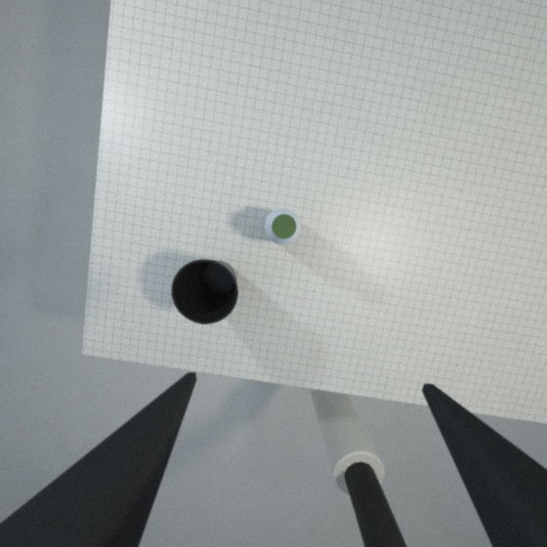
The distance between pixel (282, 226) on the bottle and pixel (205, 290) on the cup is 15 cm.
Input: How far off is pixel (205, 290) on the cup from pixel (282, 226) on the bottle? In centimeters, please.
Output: 15 cm.
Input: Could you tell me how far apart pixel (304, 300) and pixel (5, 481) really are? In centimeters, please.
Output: 139 cm.
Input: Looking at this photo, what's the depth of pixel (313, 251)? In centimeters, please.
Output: 38.4 cm.
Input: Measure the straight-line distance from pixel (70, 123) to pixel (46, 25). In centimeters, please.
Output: 26.3 cm.
